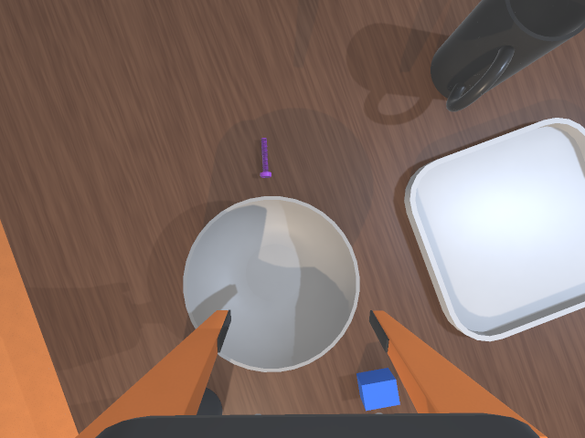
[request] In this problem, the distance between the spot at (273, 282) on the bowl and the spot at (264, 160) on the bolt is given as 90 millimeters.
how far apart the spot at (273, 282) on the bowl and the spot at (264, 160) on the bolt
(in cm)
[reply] Straight line: 9cm.
